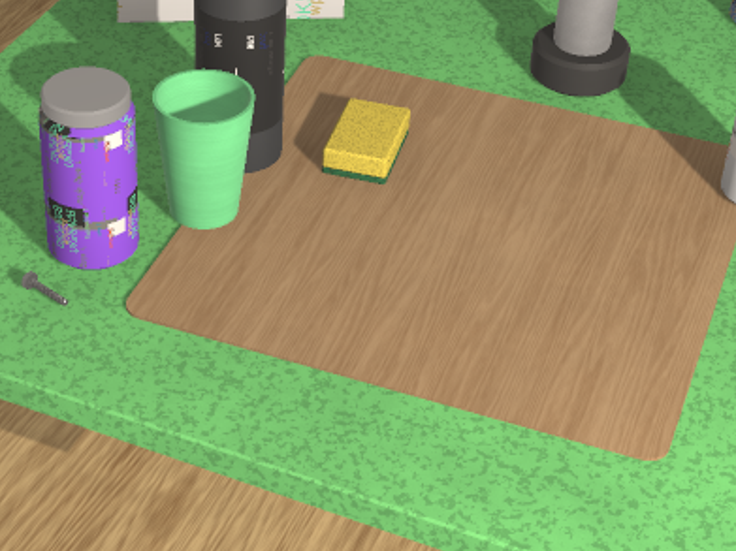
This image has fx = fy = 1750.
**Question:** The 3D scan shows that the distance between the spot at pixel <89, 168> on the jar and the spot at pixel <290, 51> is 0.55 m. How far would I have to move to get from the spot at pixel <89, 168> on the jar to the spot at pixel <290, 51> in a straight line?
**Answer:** It comes to 0.55 m.

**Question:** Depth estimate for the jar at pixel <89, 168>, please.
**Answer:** 1.84 m from the camera.

